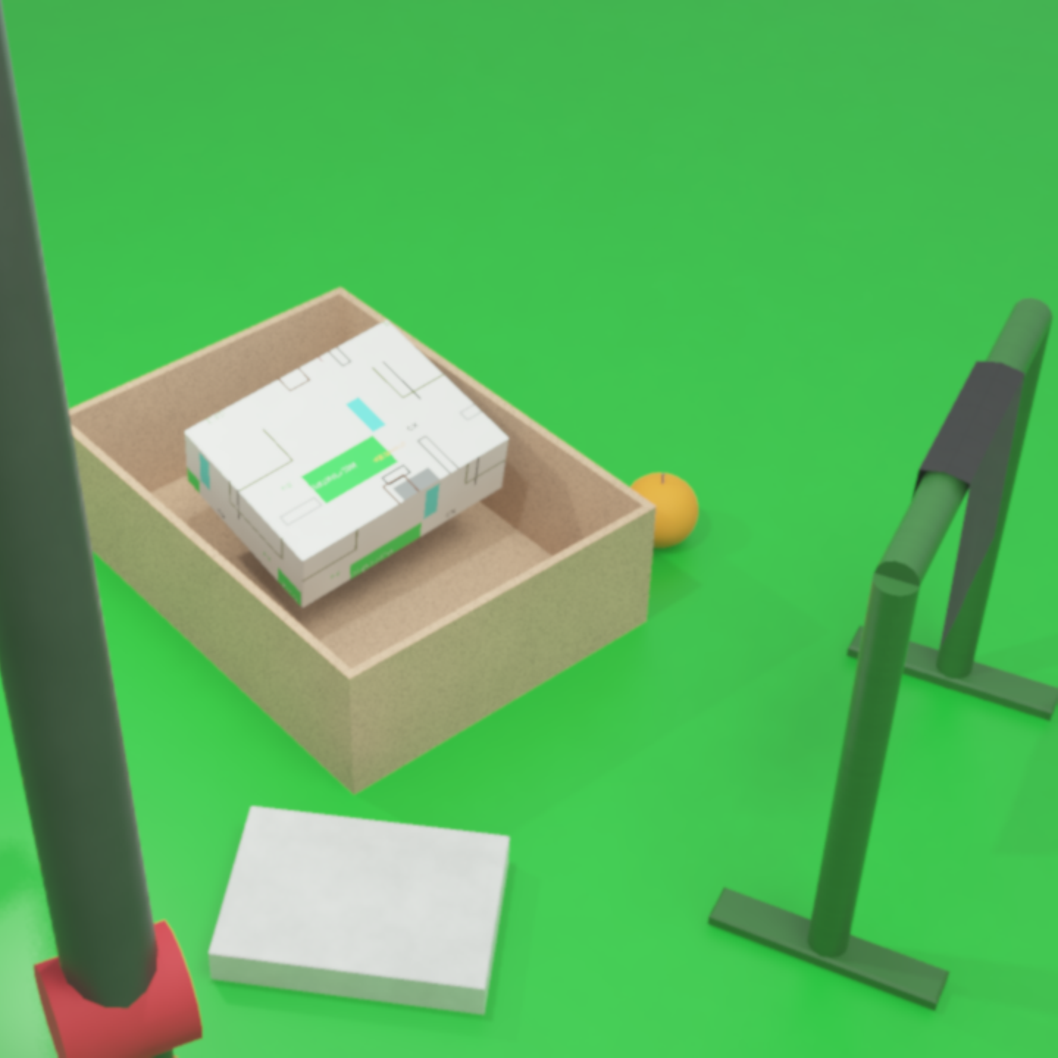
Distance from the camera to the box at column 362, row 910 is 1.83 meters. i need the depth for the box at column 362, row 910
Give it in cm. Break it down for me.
Depth ≈ 183.0 cm (your figure)
Answer: 183.0 cm
